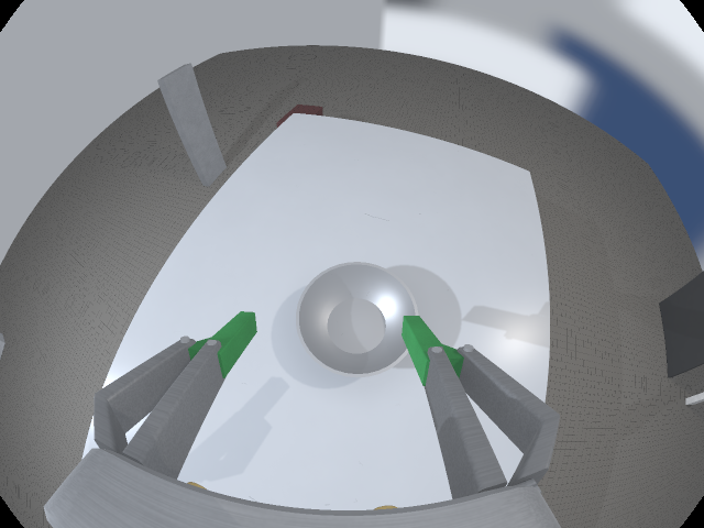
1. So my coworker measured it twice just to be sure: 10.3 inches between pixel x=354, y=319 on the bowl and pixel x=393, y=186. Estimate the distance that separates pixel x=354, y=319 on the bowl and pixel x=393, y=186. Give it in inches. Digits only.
10.3
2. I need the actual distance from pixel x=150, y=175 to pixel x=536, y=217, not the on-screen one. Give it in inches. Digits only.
115.7
